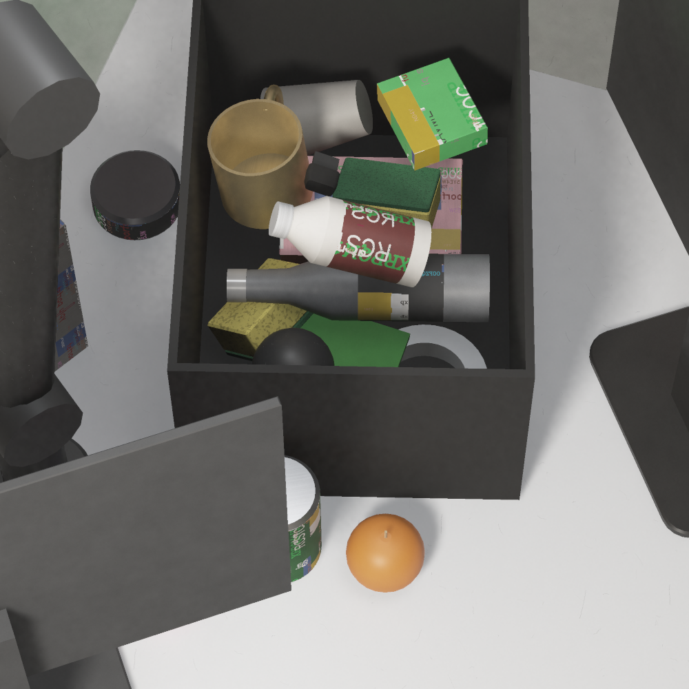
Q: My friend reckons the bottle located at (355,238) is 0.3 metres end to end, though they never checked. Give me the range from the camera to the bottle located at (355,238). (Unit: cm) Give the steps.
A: Real size ≈ 13.7 cm
Edge pixels: (271, 217), (427, 256)
Size in pixels = sqrt((427 - 271)^2 + (256 - 217)^2) = 161 px
Focal length ≈ 2460 px
Depth = focal length * real size / size in pixels = 2460 * 13.7 / 161 = 209.3 cm
